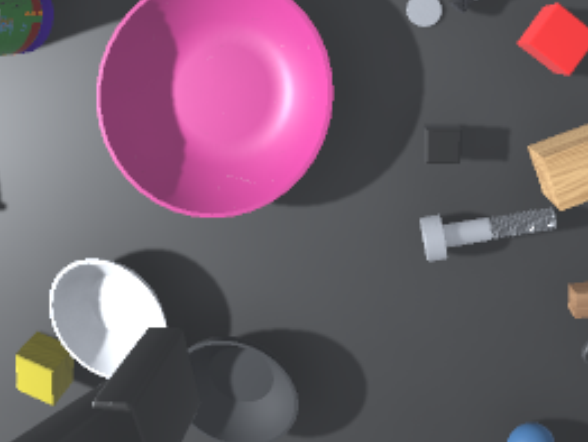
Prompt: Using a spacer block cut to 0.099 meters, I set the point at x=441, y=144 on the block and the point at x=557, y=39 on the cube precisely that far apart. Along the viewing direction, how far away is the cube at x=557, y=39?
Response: About 0.27 meters.

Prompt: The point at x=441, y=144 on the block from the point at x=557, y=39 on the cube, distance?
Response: 0.099 meters.

